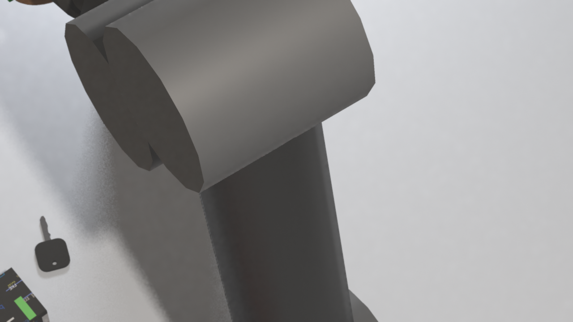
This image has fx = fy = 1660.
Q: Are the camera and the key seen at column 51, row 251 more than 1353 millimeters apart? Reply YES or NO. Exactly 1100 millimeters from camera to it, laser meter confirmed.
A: NO
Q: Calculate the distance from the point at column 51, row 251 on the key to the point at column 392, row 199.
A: 231 millimeters
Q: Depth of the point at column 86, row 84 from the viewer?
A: 849 millimeters
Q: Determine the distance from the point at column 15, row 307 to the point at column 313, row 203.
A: 336 millimeters
